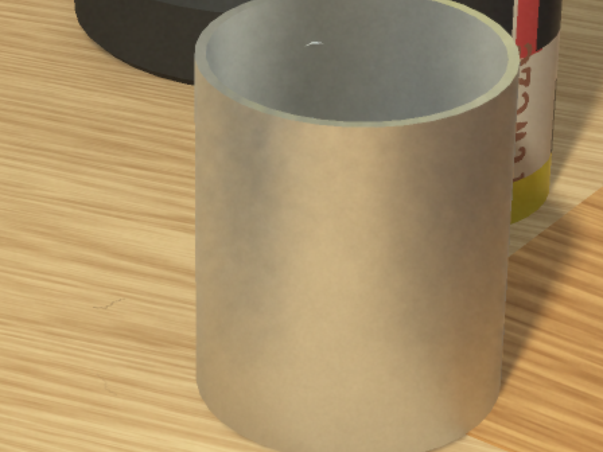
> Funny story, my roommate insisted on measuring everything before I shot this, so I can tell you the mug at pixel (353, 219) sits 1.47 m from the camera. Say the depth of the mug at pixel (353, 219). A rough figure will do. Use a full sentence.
The camera sees the mug at pixel (353, 219) at a depth of 1.47 m.
